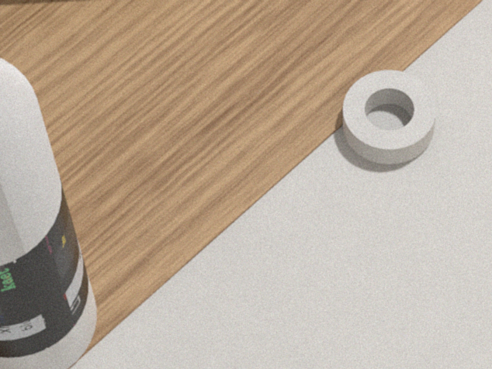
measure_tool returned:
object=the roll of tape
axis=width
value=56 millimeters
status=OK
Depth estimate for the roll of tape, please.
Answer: 1099 millimeters
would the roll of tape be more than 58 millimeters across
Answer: no
